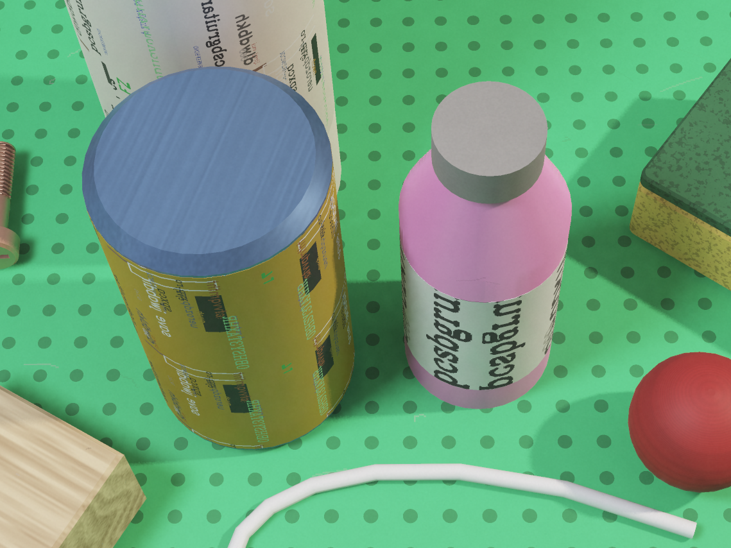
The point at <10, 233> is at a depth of 0.479 metres.
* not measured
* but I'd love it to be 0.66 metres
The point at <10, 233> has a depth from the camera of 0.479 metres.
